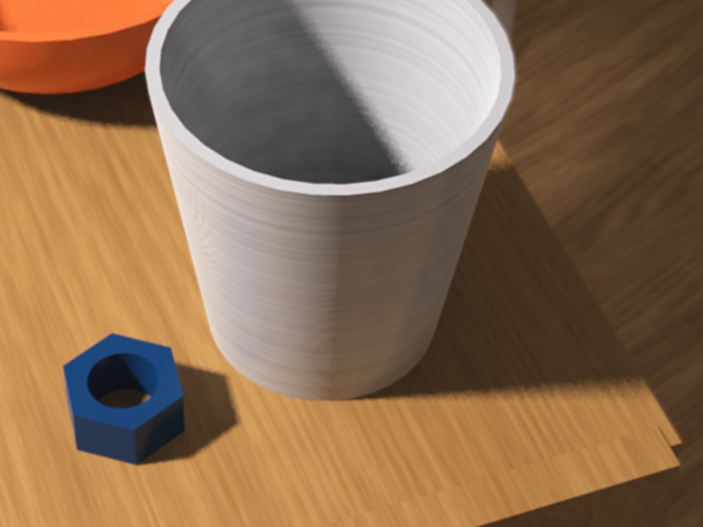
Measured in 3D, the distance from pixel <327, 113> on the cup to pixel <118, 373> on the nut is 81 mm.
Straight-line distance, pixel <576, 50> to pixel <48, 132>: 2259 mm.
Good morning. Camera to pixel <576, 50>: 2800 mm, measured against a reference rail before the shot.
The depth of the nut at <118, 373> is 502 mm.
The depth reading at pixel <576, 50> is 2800 mm.
